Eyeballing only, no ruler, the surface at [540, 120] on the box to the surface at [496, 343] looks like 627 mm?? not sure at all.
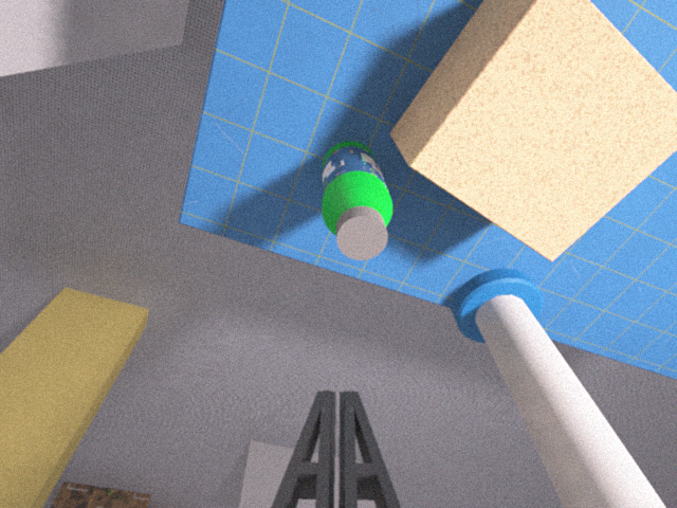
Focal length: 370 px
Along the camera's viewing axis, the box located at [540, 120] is 226 mm out.
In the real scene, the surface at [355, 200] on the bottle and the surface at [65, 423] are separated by 1322 mm, point to point.
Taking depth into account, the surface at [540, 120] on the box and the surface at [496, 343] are 203 mm apart.
